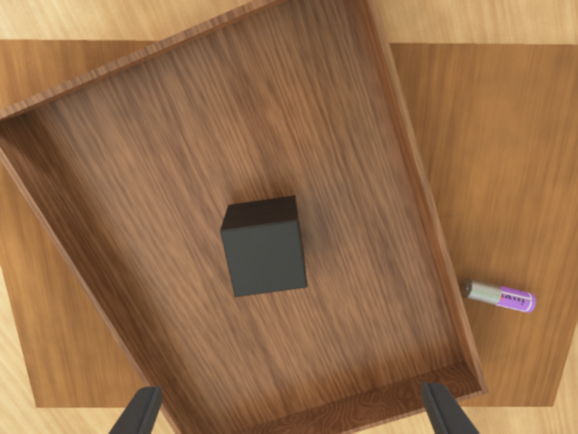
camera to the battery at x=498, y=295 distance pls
I'd say 32.2 centimetres.
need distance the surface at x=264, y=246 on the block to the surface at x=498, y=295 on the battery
I get 17.6 centimetres.
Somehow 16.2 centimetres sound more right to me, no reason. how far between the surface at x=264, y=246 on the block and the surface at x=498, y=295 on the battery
Roughly 17.6 centimetres.
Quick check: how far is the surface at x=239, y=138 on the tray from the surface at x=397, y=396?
roughly 22.7 centimetres
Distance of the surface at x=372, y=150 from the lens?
The camera is 29.3 centimetres from the surface at x=372, y=150.
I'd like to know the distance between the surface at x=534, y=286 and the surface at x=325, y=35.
They're about 23.4 centimetres apart.
